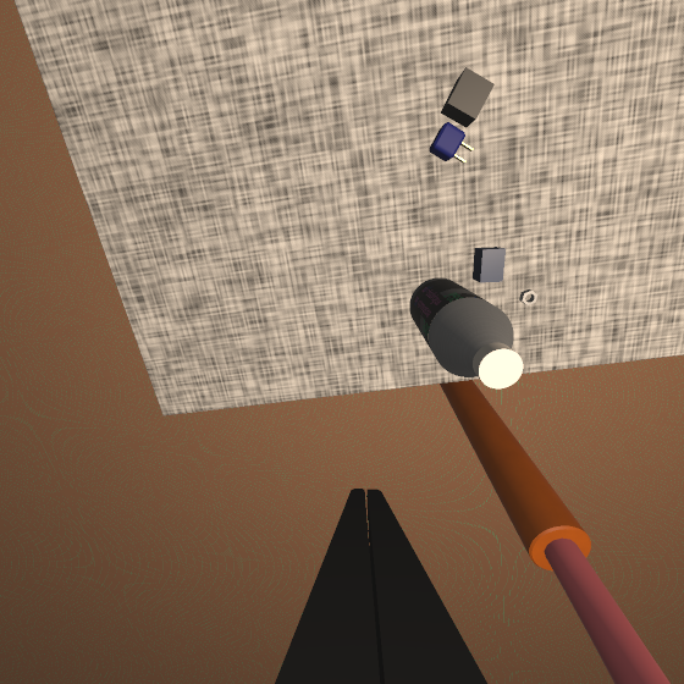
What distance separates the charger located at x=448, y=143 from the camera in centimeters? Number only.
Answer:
34.2
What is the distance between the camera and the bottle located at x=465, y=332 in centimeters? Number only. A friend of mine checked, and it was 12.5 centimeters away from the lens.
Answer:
12.5
